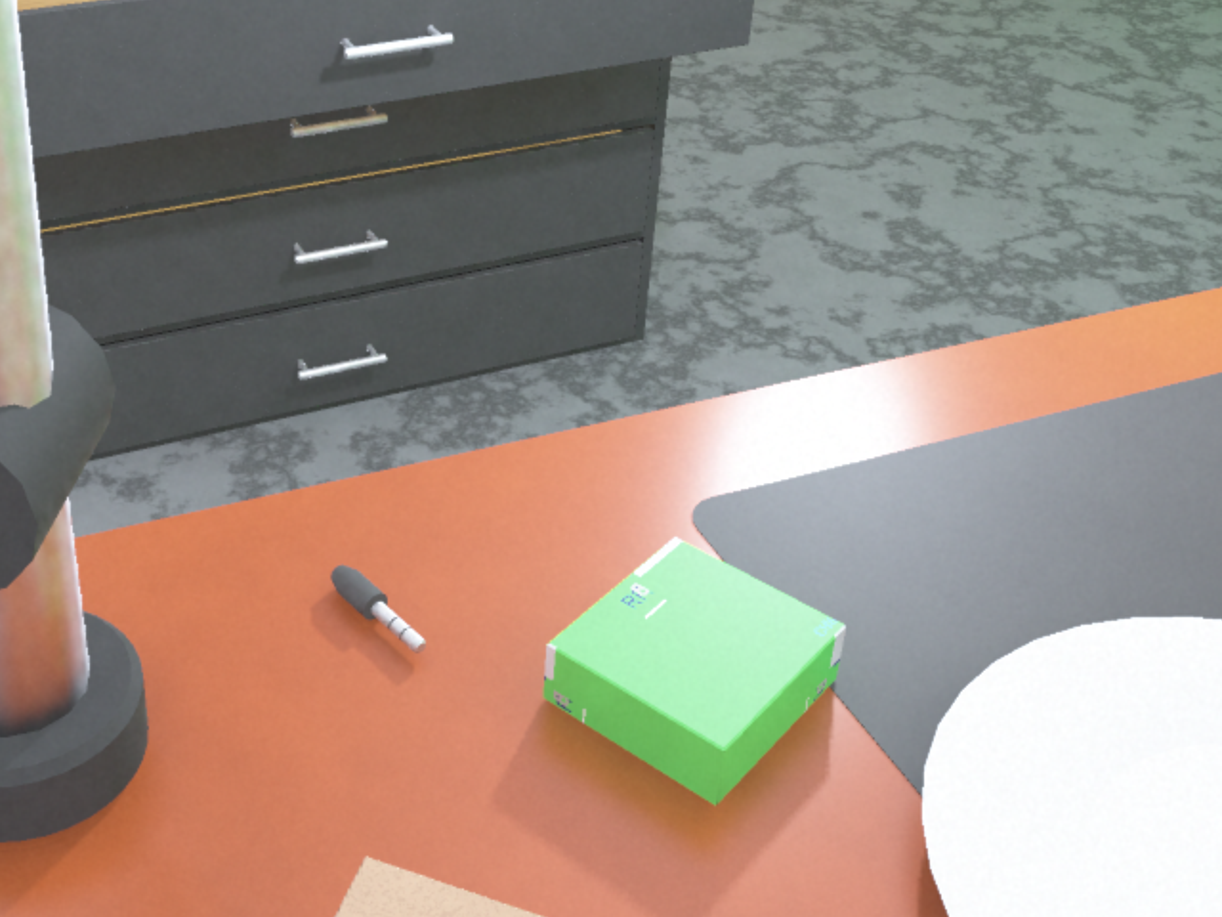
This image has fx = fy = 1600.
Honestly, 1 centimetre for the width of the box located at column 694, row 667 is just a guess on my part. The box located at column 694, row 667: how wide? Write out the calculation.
Depth ~ 60.8 cm
Edge pixels: (598, 601), (792, 723)
Apparent size = sqrt((792 - 598)**2 + (723 - 601)**2) = 229 px
Actual size = depth * apparent size / focal length = 60.8 * 229 / 1600 = 8.7 cm
